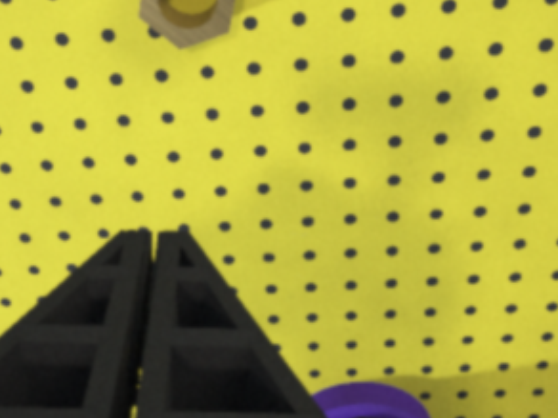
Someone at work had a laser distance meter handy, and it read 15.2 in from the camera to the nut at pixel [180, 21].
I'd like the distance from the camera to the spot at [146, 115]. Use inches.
17.1 in.
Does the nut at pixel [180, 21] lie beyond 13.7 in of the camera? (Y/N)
Y.
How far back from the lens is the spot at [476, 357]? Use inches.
21.7 in.
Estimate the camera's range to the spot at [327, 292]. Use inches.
20.3 in.
